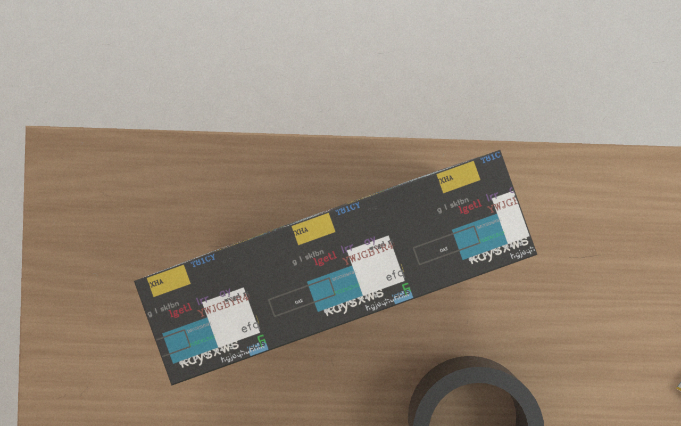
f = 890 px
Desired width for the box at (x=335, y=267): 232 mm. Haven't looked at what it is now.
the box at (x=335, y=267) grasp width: 57 mm
